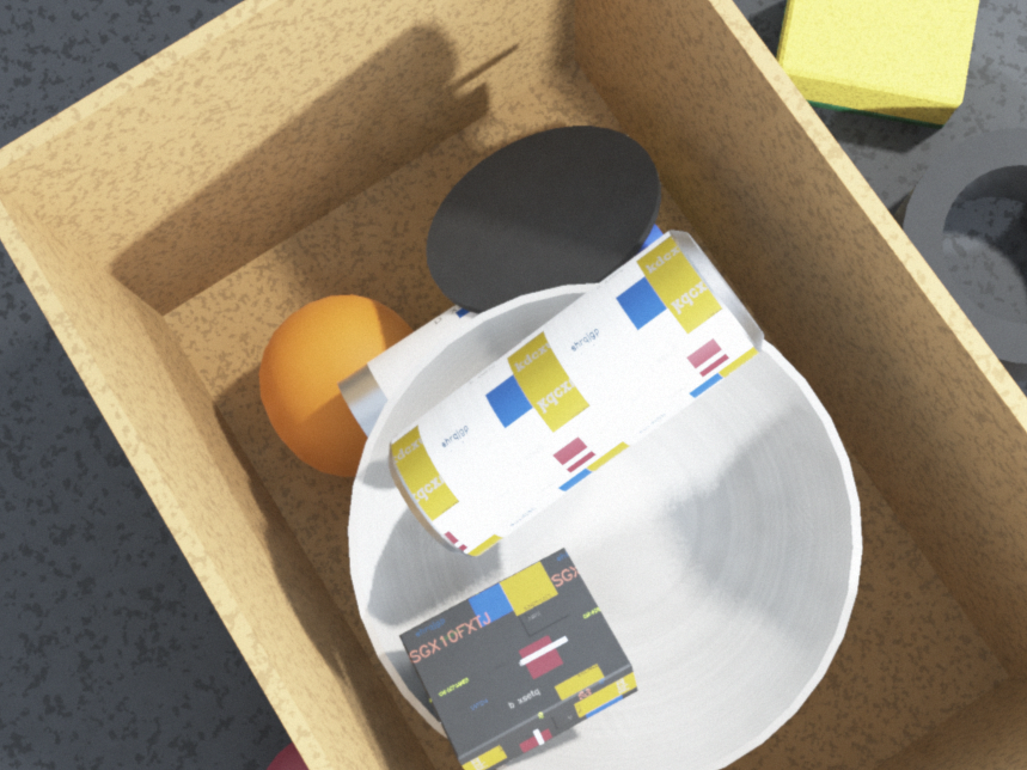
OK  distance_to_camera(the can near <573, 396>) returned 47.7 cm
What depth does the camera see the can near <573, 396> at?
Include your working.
Distance from the camera ≈ 47.7 cm (your figure)
No estimate is needed, so the answer is 47.7 cm.
